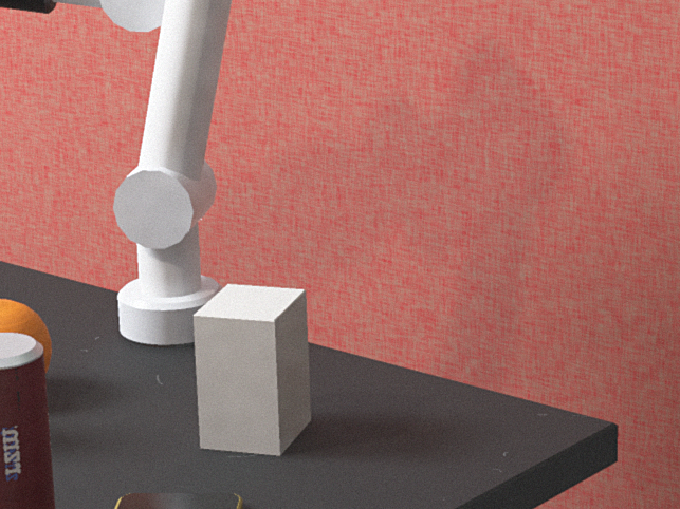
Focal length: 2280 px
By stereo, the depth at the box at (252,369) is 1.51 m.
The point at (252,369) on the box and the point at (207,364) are 0.03 m apart.
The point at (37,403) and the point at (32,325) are 0.28 m apart.
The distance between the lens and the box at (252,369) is 1.51 m.
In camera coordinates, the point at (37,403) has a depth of 1.34 m.
